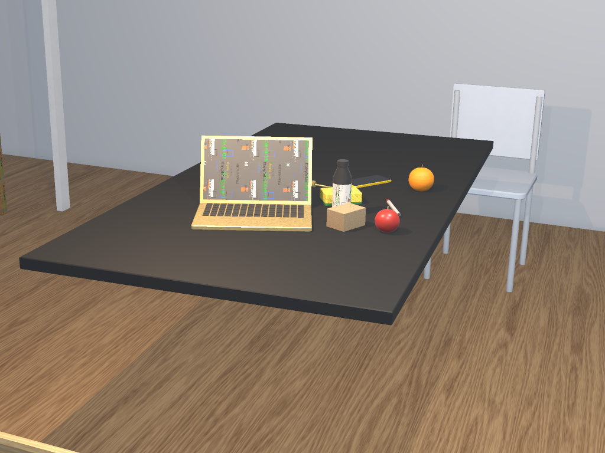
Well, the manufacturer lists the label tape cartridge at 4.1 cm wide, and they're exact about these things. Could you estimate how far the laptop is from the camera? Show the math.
True span ≈ 30.1 cm
Endpoints: (200, 182), (311, 184)
Apparent span = √((311 − 200)² + (184 − 182)²) = 111 px
Focal length ≈ 870 px
Depth = focal length × true span ÷ apparent span = 870 × 30.1 ÷ 111 = 235.9 cm
